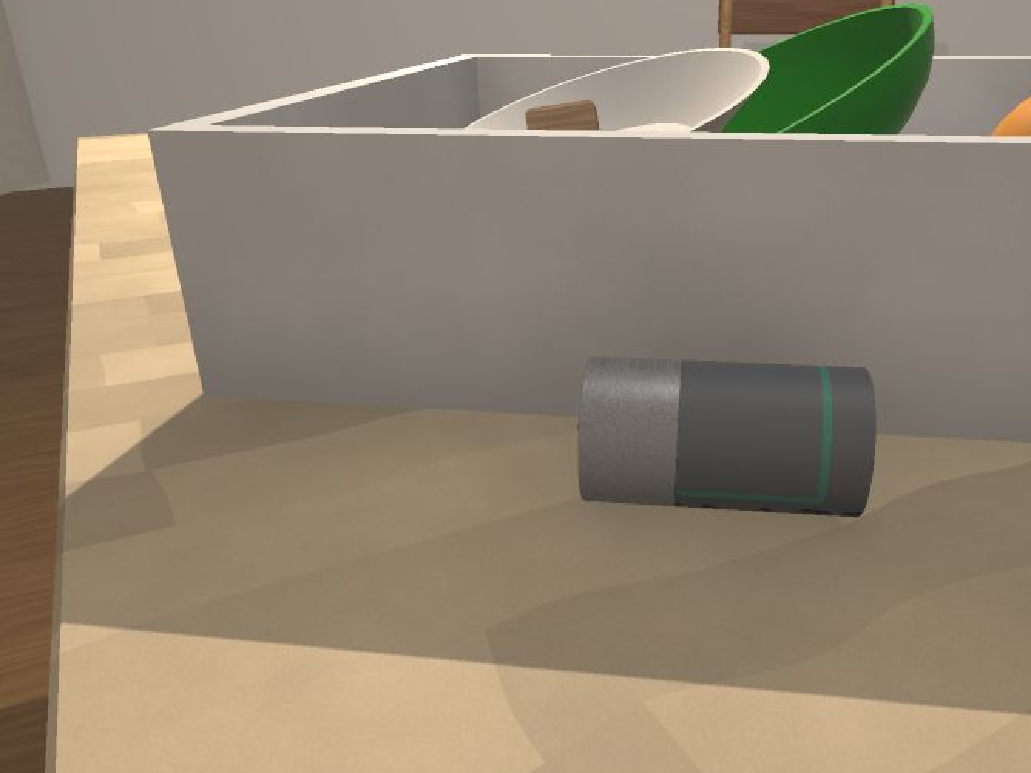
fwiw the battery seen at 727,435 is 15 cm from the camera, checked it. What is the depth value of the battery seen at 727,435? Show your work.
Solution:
Depth = 15.0 cm (your figure)
So the depth is 15.0 cm.
